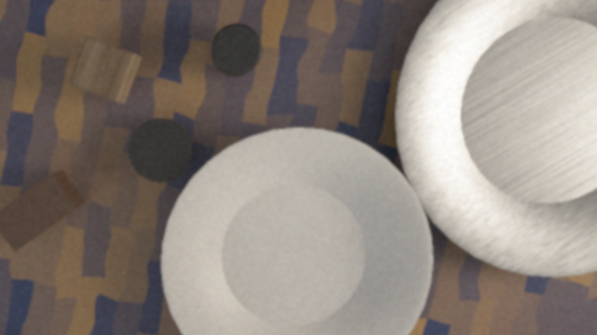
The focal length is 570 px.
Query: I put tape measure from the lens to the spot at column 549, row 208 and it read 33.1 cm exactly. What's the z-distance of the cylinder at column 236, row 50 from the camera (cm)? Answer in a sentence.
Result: The depth is 27.5 cm.
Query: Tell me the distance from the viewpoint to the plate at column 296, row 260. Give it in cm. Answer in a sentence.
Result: That's 31.4 cm.
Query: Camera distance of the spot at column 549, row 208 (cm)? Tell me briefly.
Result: 33.1 cm.
